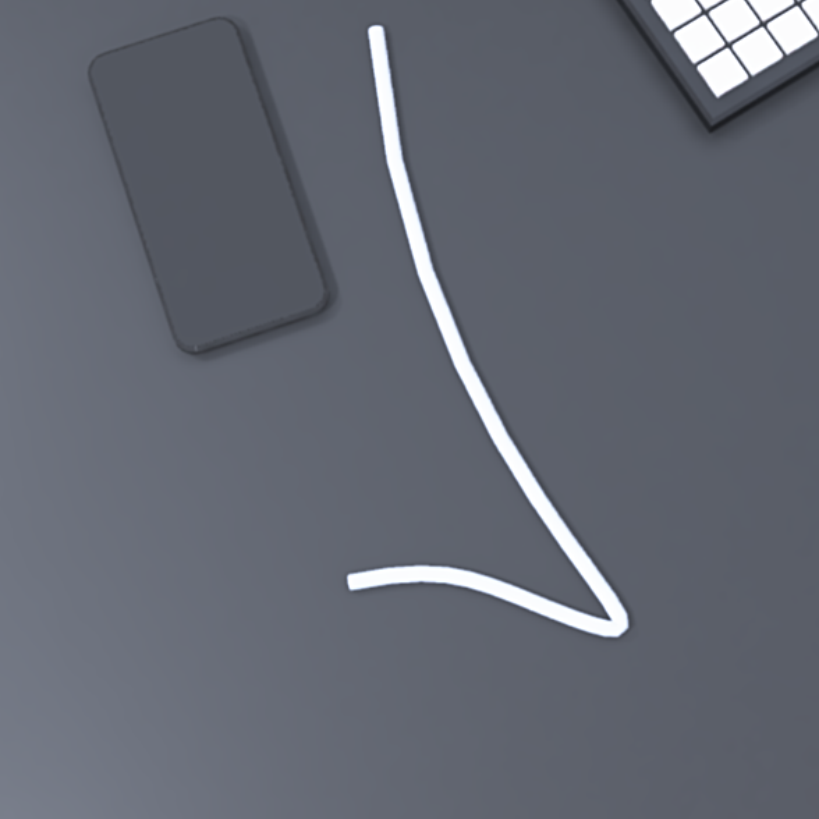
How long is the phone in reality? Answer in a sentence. The overall length of the phone works out to 15 cm.
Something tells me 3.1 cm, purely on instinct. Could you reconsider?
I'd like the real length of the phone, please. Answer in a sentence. The overall length of the phone works out to 15 cm.
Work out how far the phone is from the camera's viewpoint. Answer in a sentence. The distance between the lens and the phone is 102.6 cm.
